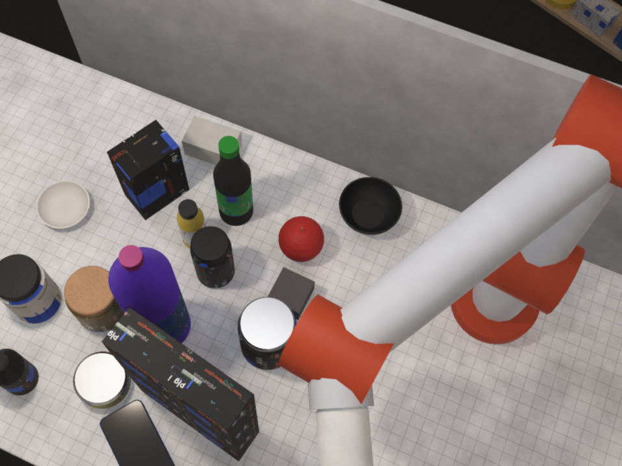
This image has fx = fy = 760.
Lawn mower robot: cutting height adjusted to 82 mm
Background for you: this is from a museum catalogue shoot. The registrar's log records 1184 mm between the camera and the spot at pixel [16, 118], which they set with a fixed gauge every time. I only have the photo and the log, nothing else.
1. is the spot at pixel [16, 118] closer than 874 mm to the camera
no
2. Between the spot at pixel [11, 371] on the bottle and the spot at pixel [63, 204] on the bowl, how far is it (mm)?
roughly 284 mm
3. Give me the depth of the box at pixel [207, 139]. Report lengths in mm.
roughly 1135 mm
